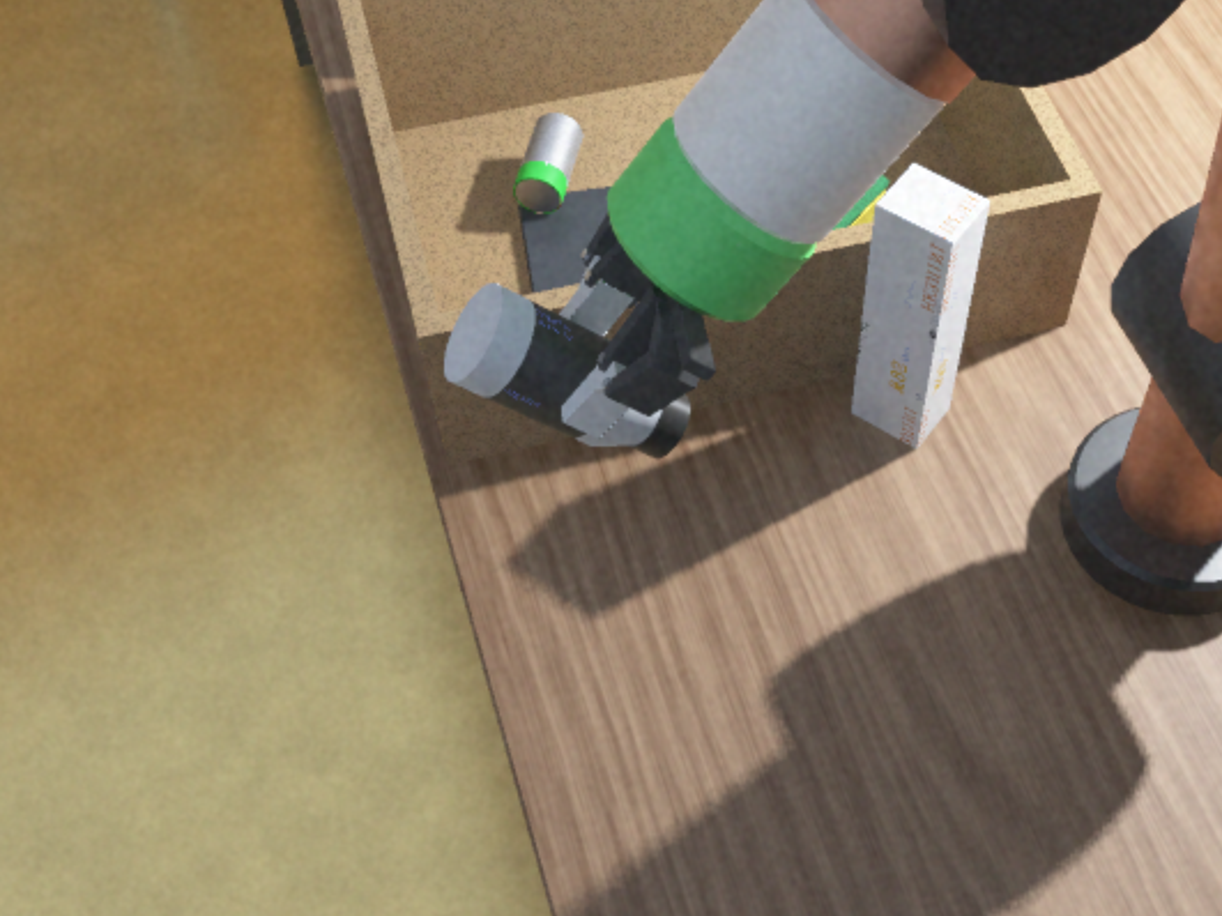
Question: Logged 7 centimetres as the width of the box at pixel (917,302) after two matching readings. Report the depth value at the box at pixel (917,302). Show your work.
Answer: True size ≈ 7.0 cm (your figure)
Opposite edges: (867, 297), (964, 315)
Apparent size = √((964 - 867)² + (315 - 297)²) = 99 px
Focal length ≈ 1650 px
Depth = focal length · true size / apparent size = 1650 · 7.0 / 99 = 116.7 cm
